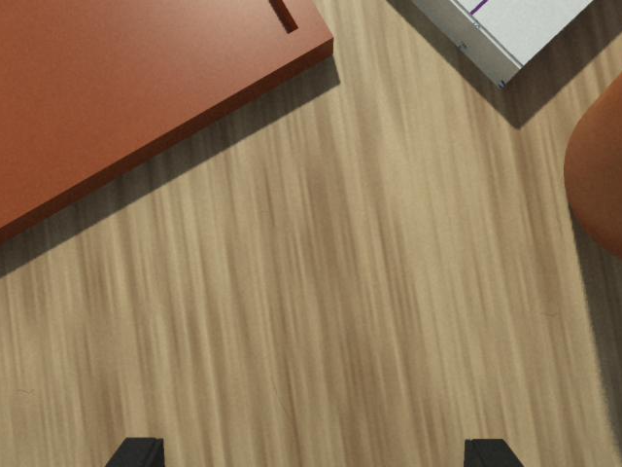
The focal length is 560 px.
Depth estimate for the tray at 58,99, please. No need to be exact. 18 centimetres.
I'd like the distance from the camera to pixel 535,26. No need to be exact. I'd say 16 centimetres.
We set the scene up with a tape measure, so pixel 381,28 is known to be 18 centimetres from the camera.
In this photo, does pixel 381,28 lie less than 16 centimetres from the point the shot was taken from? no
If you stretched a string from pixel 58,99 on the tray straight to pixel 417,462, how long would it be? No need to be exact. 16 centimetres
